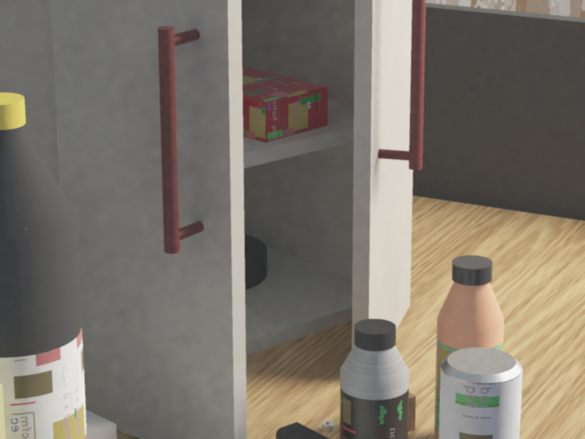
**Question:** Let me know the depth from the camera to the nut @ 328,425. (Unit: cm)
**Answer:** The depth is 134.3cm.

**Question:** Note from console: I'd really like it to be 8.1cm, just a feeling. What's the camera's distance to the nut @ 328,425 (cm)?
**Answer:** Depth: 134.3cm.

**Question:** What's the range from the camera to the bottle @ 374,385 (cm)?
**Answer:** The camera is 123.5cm from the bottle @ 374,385.

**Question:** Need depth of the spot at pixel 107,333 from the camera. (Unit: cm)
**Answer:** Around 132cm.

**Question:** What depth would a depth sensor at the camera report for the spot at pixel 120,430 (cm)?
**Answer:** Approximately 134cm.

